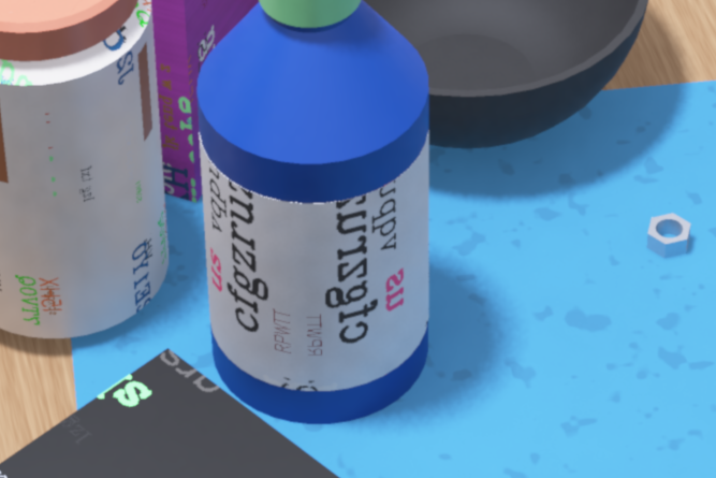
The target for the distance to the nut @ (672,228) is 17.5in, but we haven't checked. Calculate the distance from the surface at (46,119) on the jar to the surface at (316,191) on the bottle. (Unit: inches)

3.4in

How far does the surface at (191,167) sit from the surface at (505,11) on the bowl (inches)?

5.4in

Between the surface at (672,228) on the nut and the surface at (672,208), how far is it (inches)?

0.5in

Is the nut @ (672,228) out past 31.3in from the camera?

Yep

